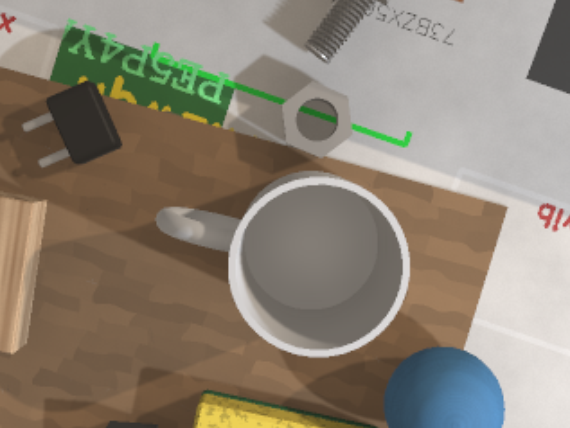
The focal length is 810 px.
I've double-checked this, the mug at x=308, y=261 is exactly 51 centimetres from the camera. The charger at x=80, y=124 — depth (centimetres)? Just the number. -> 48.4
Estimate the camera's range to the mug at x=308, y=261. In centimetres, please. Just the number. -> 51
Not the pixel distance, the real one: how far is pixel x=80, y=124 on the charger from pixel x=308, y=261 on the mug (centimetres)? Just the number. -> 16.2
